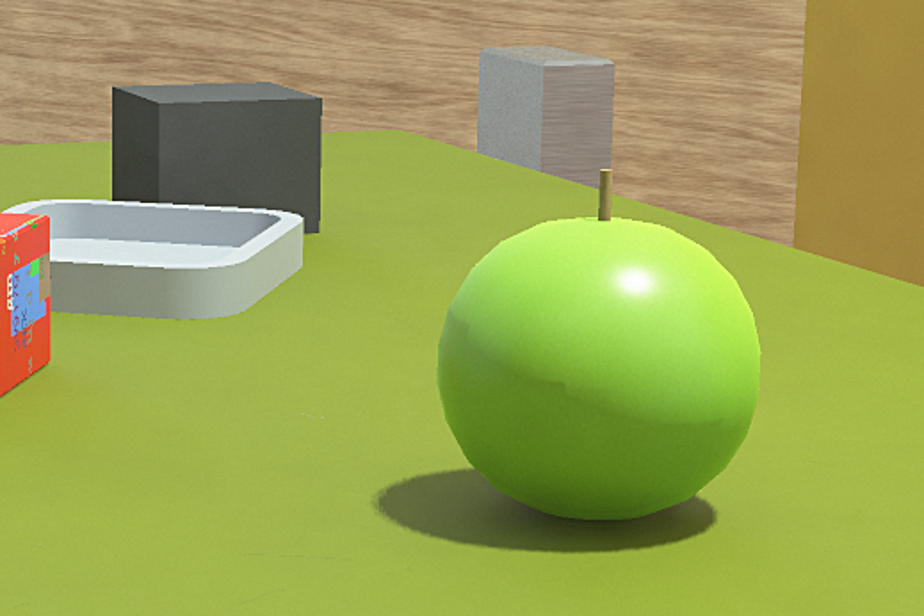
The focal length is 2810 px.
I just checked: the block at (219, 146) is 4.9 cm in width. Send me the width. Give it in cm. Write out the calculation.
Physical size ≈ 4.9 cm (your figure)
So the width is 4.9 cm.
